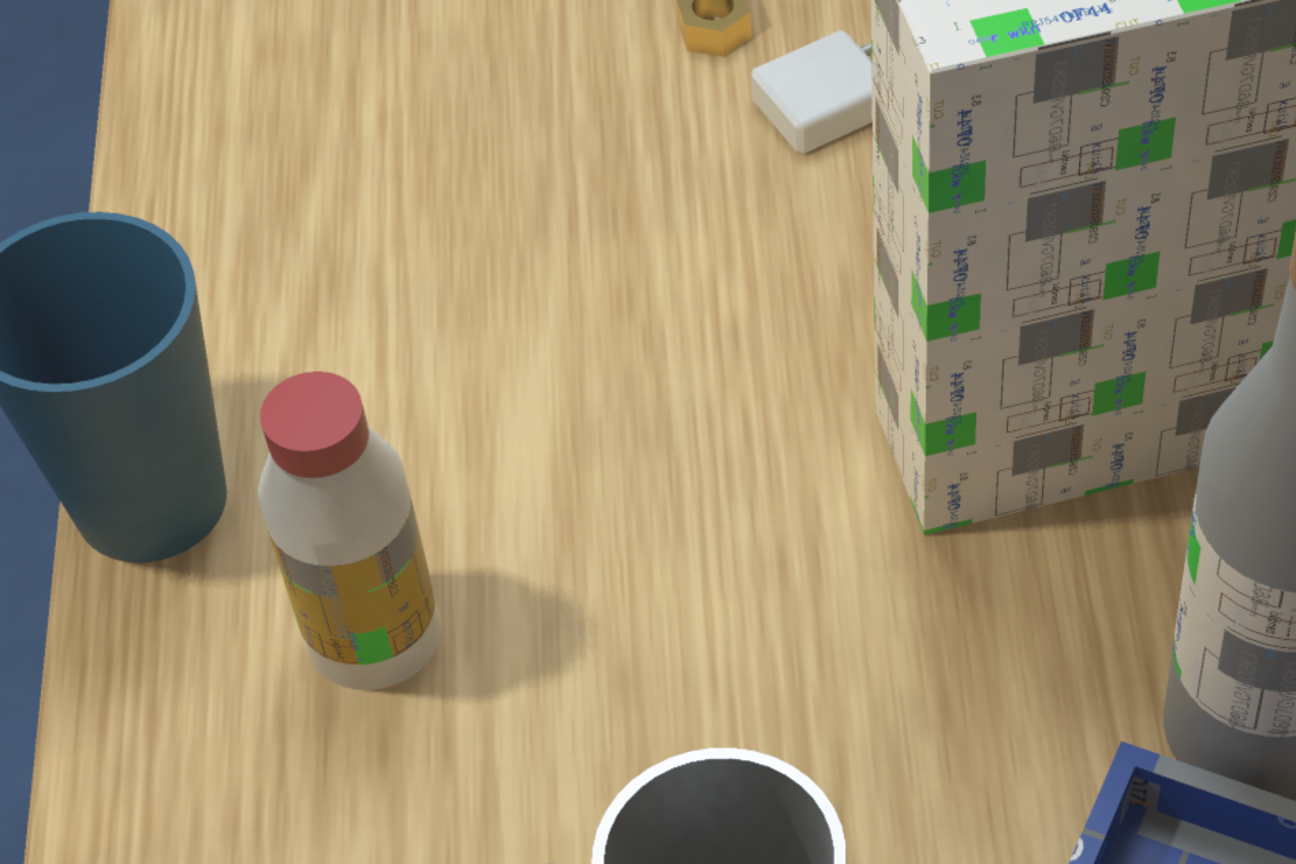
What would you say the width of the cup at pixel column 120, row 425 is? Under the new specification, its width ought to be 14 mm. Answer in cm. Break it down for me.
Distance ≈ 84.4 cm
Edges: (22, 441), (201, 328)
Size in pixels = √((201 - 22)² + (441 - 328)²) = 212 px
Focal length ≈ 2710 px
Real size = distance · size in pixels / focal length = 84.4 · 212 / 2710 = 6.6 cm
